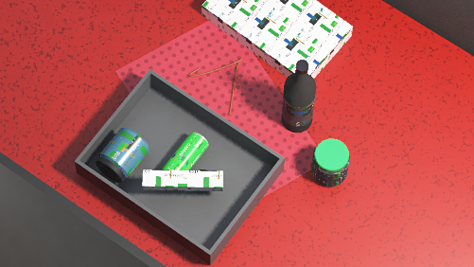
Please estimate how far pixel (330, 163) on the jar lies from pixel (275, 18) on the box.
0.43 metres
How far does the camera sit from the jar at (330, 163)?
3.88 metres
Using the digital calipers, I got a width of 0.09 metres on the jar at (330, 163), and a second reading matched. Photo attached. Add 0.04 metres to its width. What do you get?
0.13 metres
